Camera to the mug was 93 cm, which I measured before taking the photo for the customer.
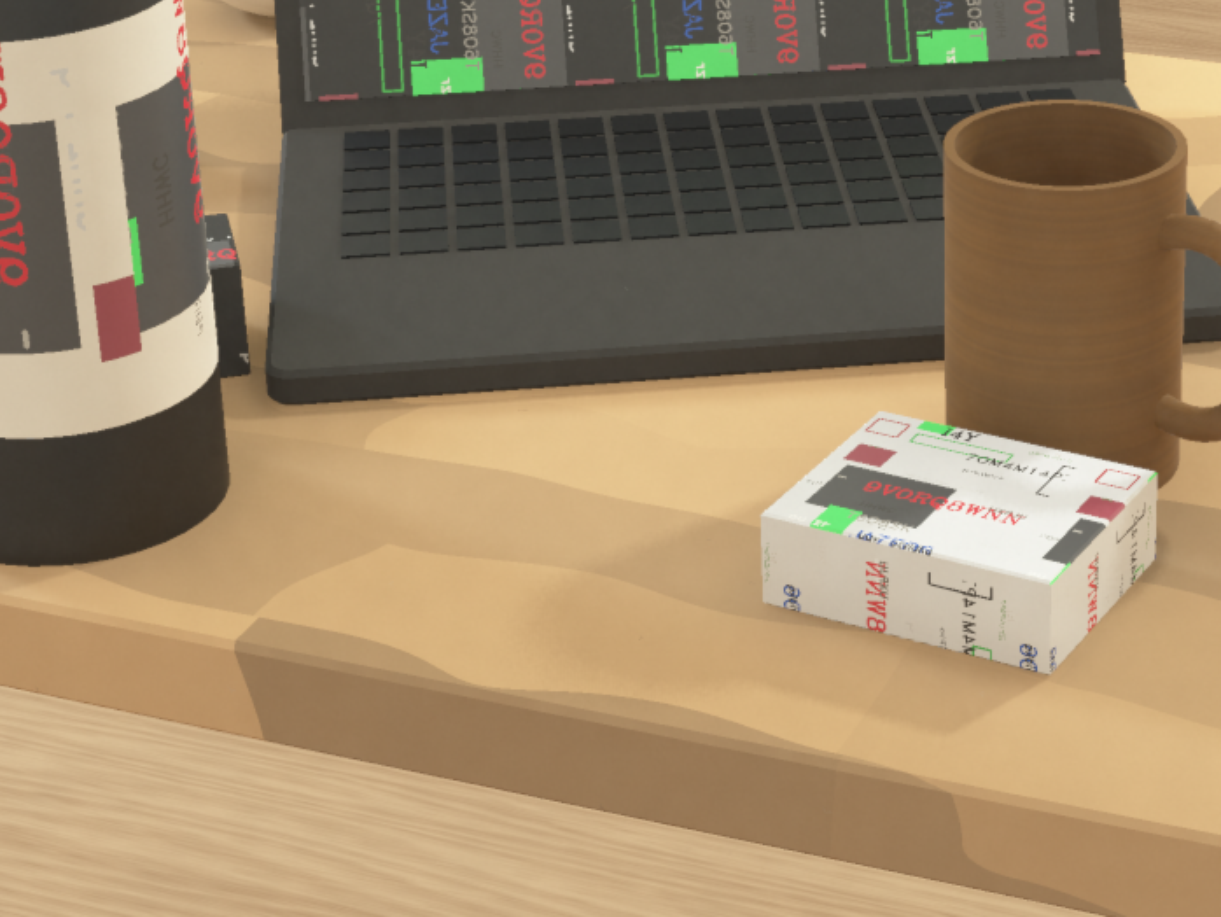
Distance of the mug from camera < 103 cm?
yes

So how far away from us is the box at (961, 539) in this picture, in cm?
88 cm

